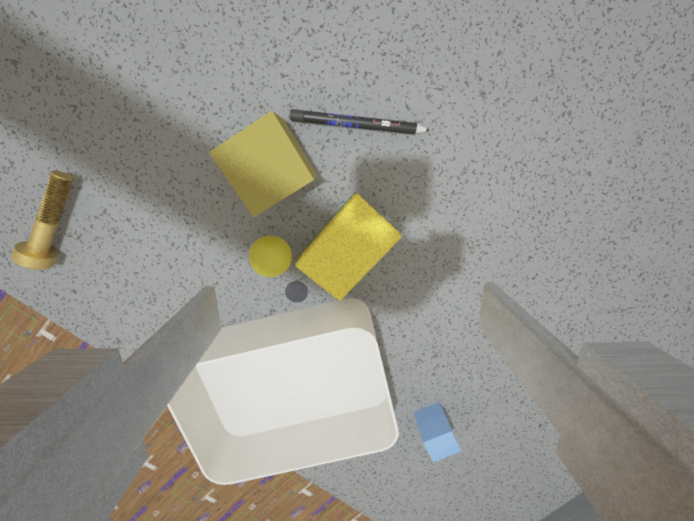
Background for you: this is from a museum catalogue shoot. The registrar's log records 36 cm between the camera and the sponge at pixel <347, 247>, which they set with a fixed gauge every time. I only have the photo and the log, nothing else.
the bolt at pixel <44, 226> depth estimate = 34.7 cm.
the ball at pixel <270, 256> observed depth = 34.6 cm.
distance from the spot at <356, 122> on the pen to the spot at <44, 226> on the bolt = 35.4 cm.
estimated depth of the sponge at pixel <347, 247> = 36 cm.
